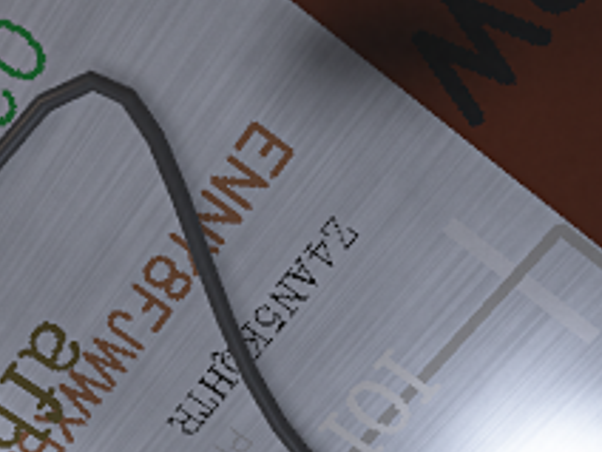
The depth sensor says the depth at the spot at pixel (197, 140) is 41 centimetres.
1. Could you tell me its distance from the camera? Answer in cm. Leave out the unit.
41
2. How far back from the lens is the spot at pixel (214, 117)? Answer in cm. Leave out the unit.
41
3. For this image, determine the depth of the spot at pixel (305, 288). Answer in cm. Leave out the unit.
43
